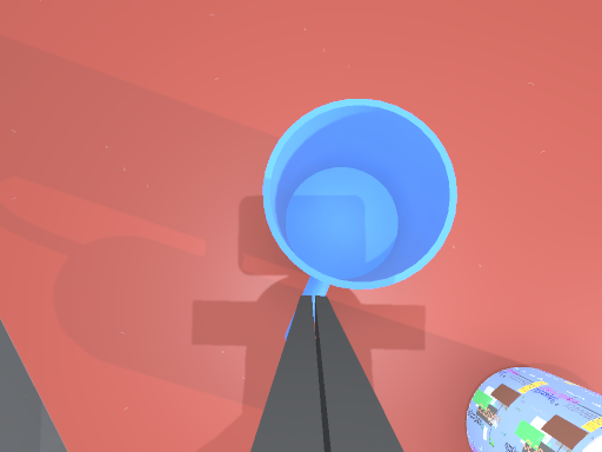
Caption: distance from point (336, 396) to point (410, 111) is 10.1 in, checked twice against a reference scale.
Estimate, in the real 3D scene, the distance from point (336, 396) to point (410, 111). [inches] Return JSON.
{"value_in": 10.1}
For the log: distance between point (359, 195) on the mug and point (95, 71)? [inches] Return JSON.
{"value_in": 8.2}
